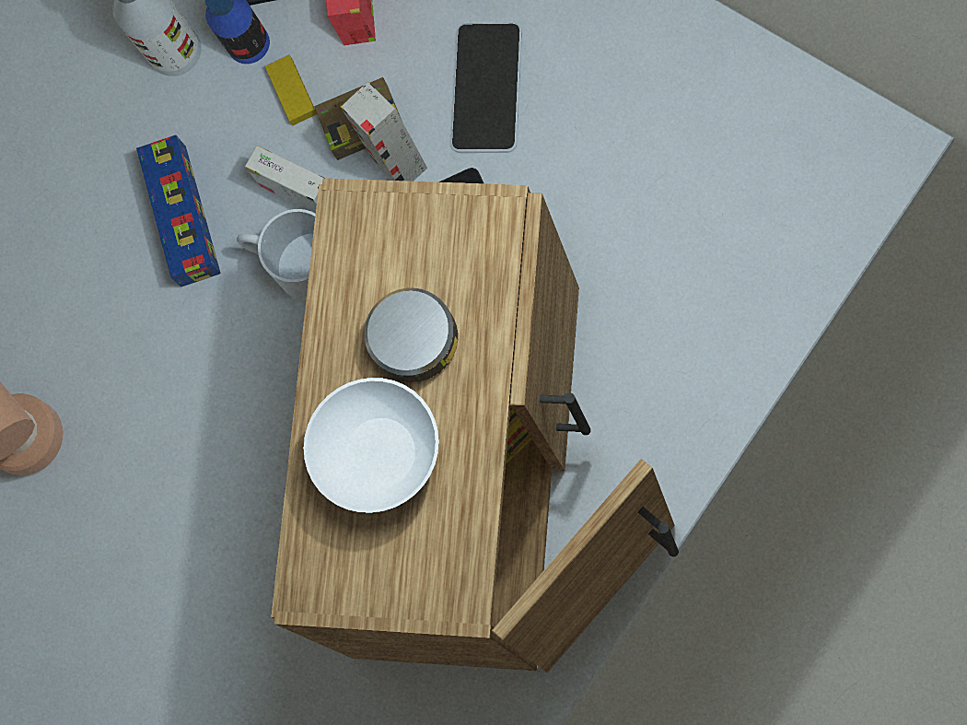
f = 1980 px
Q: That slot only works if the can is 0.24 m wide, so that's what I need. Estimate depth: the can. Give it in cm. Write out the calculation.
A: Physical span ≈ 9.0 cm
Opposite edges: (378, 301), (444, 367)
Span in pixels = √((444 - 378)² + (367 - 301)²) = 93 px
Depth = focal length × physical span / span in pixels = 1980 × 9.0 / 93 = 191.6 cm
